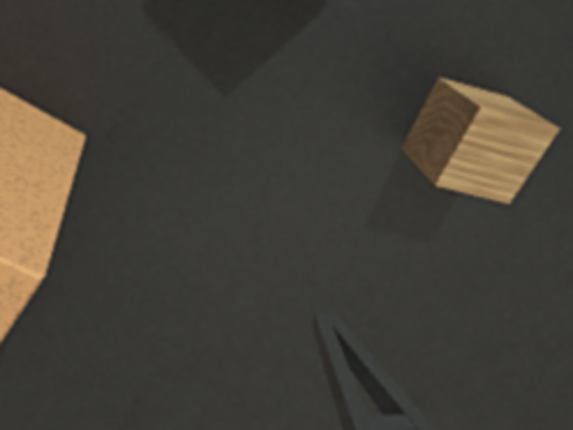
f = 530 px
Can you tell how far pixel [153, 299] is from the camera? 8.5 in
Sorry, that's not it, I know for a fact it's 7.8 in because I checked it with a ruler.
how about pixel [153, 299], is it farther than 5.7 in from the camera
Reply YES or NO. YES
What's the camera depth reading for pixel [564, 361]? 10.3 in
